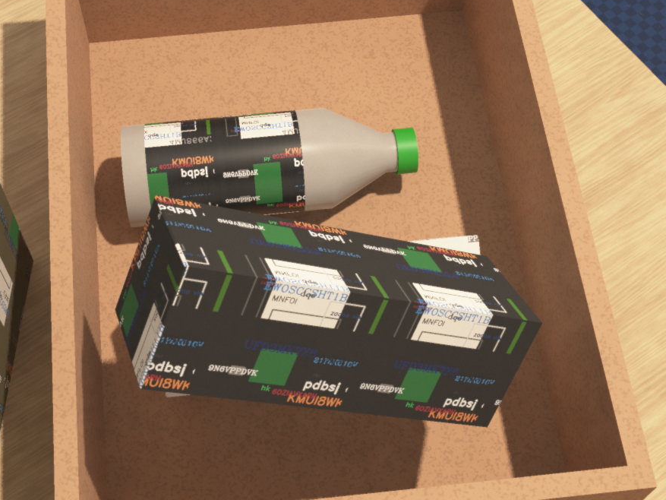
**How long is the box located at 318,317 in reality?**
about 20.7 cm

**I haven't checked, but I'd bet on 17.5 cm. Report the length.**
about 20.7 cm

